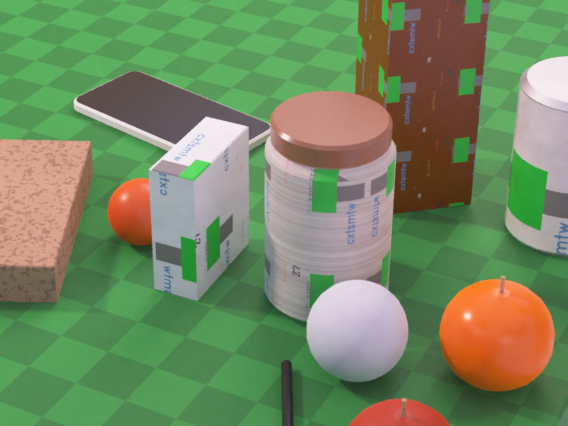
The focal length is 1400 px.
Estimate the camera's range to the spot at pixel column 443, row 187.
93.6 cm
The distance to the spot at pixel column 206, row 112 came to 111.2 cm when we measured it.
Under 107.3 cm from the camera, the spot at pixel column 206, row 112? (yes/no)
no
